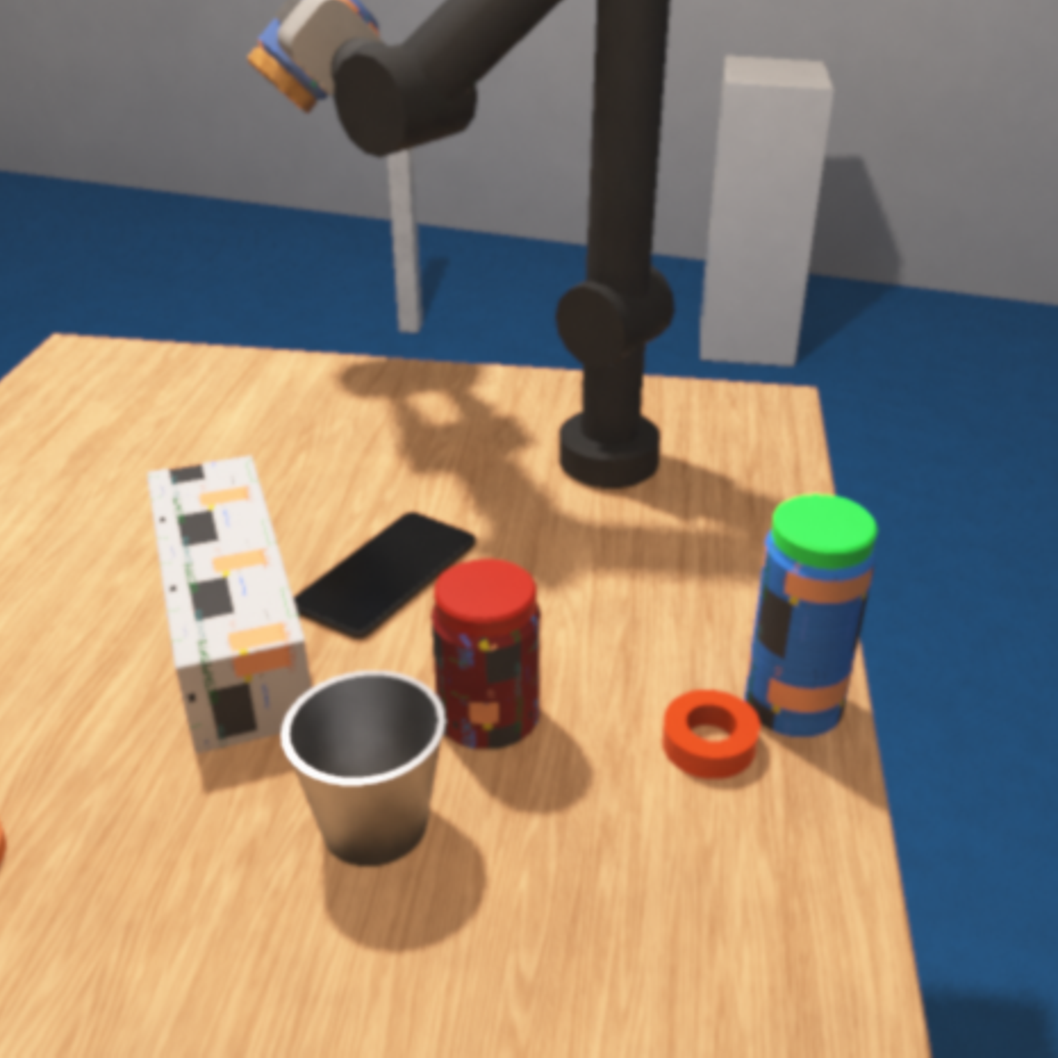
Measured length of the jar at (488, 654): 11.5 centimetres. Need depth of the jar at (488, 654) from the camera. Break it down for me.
Real size = 11.5 cm (given)
Edge pixels: (485, 560), (485, 749)
Size in the image = 749 − 560 = 189 px
Focal length ≈ 1140 px
Depth = focal length × real size / size in the image = 1140 × 11.5 / 189 = 69.4 cm
